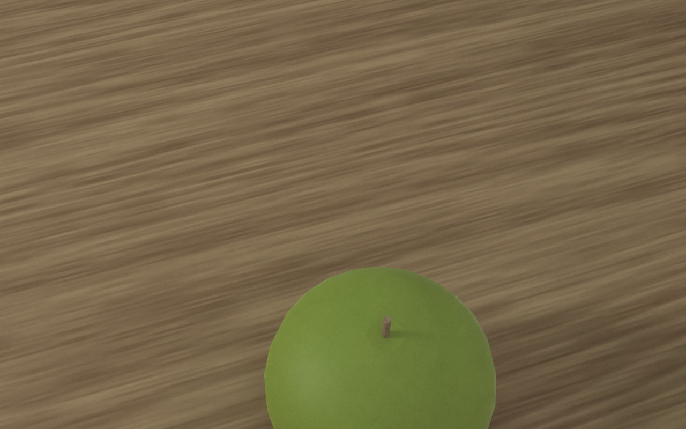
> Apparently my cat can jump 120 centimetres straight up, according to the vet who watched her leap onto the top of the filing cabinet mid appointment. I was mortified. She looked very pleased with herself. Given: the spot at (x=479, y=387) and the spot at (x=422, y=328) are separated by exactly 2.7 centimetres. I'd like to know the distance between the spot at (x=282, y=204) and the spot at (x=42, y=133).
12.8 centimetres
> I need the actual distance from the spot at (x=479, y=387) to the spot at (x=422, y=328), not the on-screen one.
2.7 centimetres
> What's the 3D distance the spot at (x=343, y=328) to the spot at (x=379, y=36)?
22.6 centimetres
